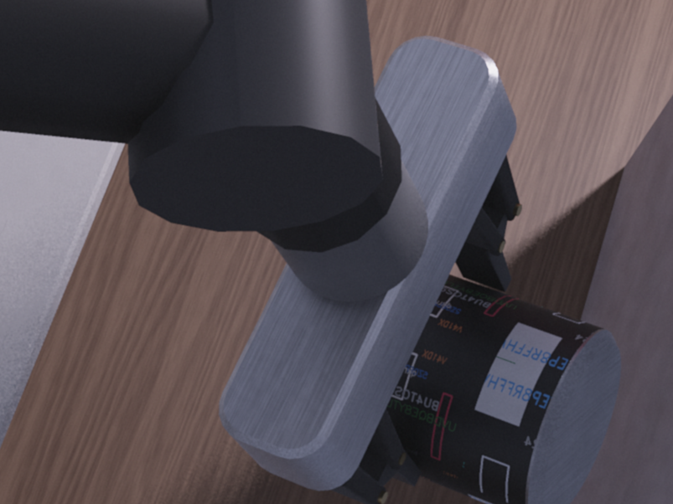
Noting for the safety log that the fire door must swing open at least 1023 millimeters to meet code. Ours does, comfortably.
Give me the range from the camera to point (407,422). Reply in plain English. Somewhere near 705 millimeters.
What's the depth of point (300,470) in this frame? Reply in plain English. 608 millimeters or so.
